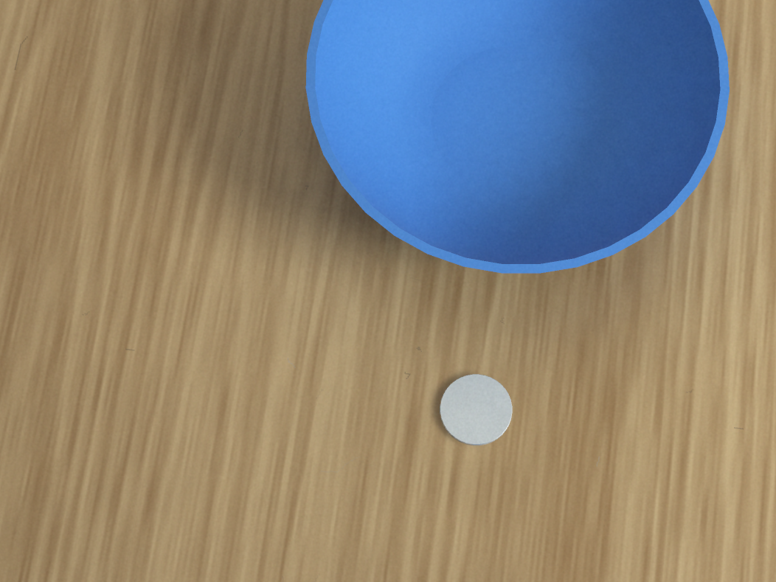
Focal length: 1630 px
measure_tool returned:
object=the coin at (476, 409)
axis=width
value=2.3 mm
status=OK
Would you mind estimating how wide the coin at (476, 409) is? It looks closer to 2.3 centimetres, so I'd double-check that 2.3 mm.
